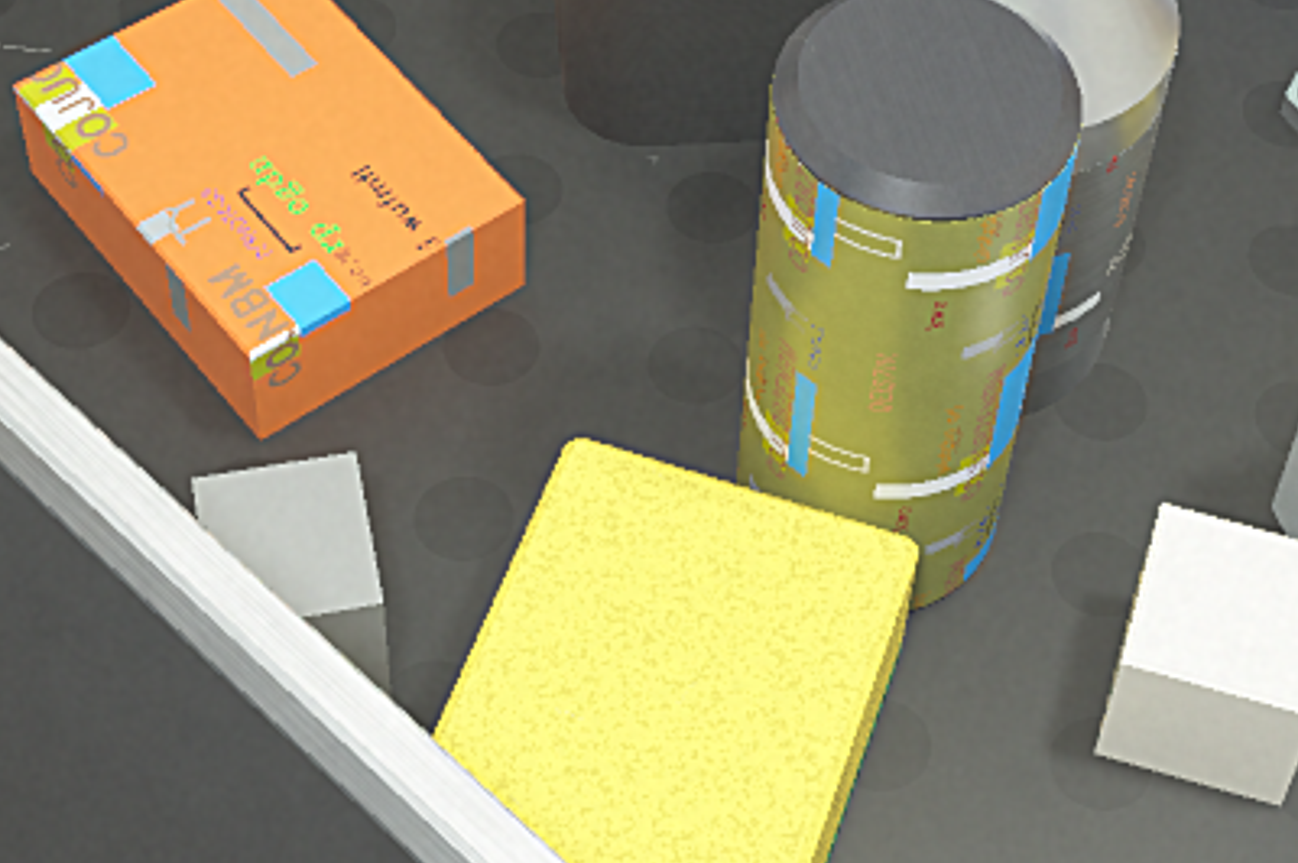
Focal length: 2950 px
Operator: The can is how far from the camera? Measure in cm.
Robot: 49.3
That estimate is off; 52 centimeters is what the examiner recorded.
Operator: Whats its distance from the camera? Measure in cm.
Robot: 52
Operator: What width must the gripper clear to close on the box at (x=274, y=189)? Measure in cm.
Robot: 9.8
